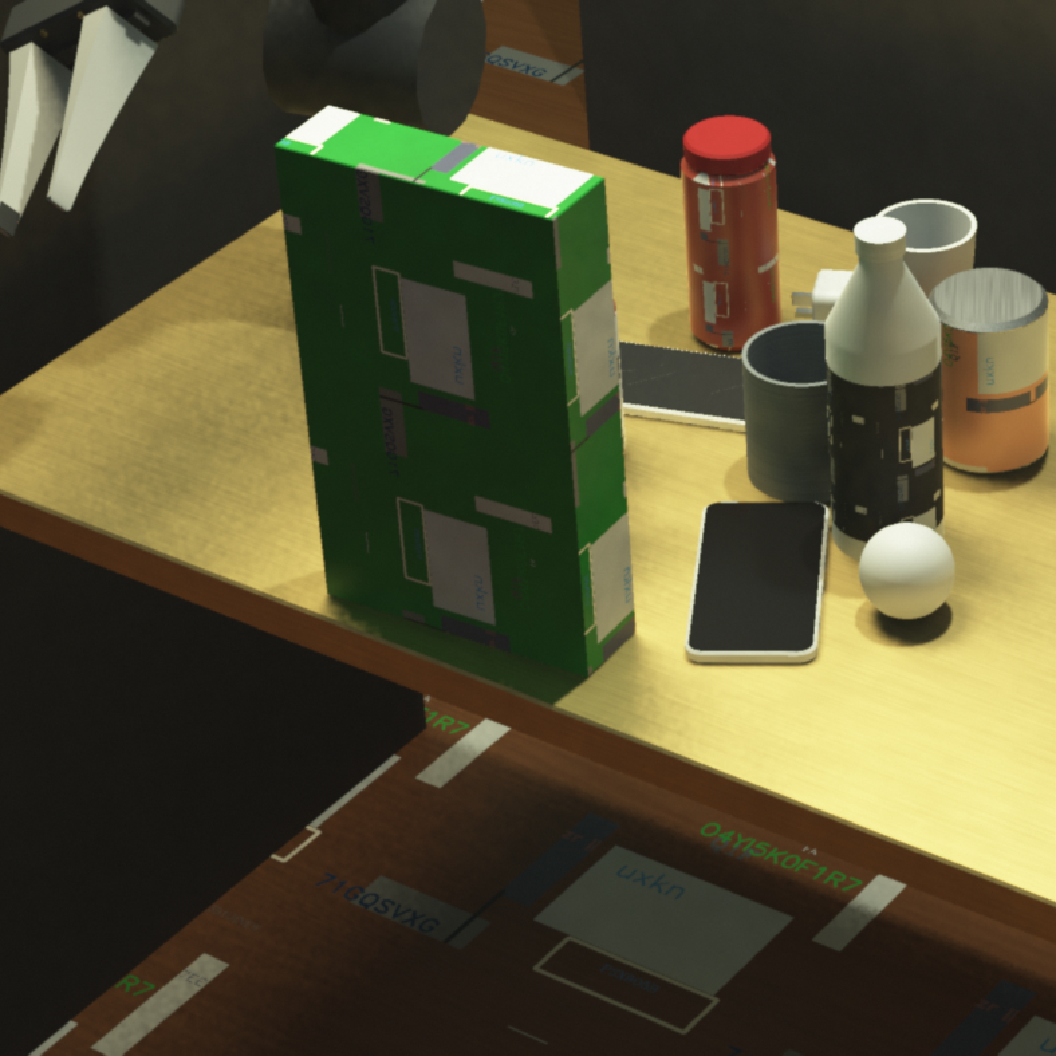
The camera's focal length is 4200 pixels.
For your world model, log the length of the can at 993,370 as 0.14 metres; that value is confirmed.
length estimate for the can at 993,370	0.14 metres
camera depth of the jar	2.97 metres
